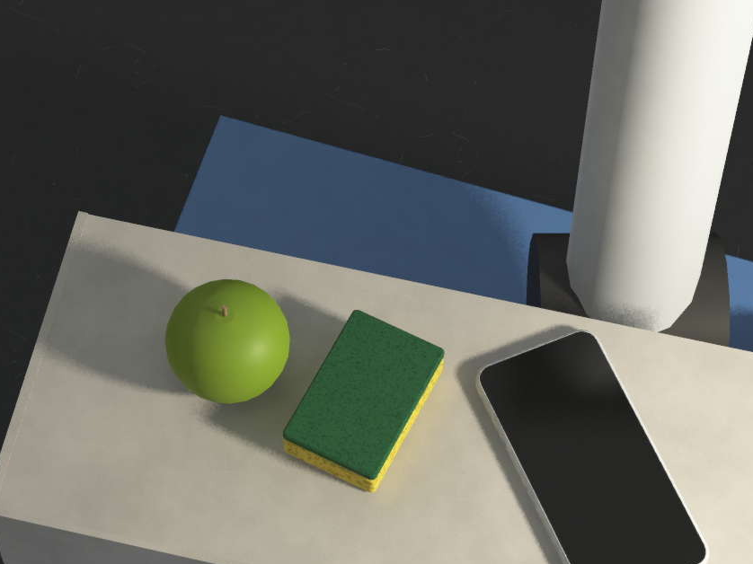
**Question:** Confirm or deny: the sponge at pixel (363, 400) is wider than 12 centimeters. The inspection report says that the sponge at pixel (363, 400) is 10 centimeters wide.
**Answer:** no

